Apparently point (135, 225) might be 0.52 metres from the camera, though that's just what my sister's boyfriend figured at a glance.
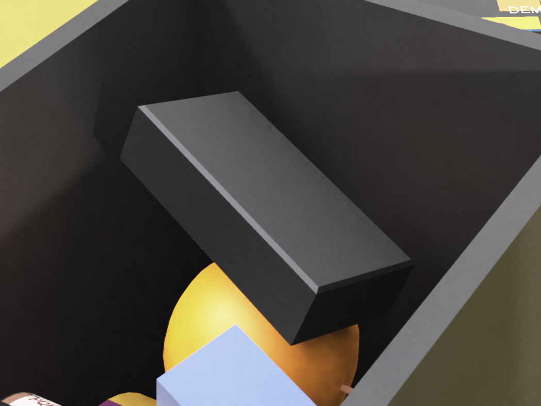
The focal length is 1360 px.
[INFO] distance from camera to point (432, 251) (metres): 0.581
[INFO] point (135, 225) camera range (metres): 0.591
